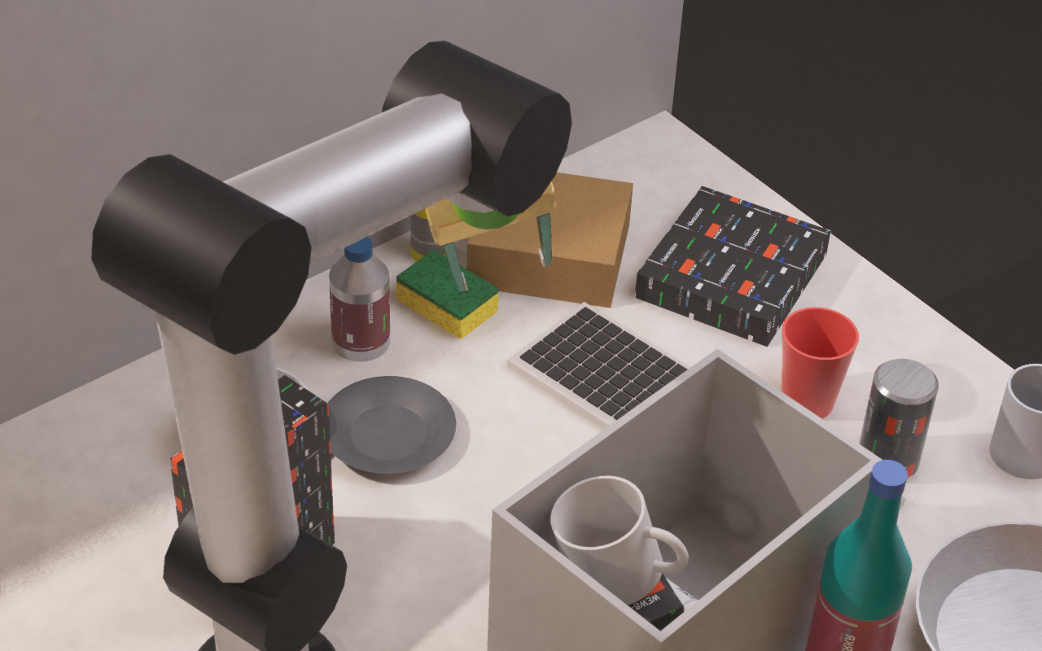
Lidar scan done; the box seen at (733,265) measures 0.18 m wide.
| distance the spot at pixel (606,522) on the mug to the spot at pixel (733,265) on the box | 0.55 m |
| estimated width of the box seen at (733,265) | 0.18 m |
